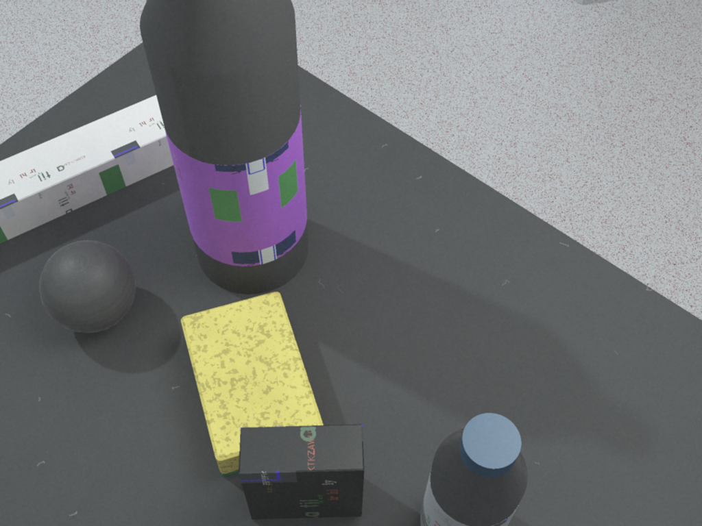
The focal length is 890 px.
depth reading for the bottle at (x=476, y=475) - 46 cm.
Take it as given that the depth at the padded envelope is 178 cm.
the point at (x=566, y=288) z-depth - 68 cm.
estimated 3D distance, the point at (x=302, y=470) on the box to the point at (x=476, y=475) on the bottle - 10 cm.
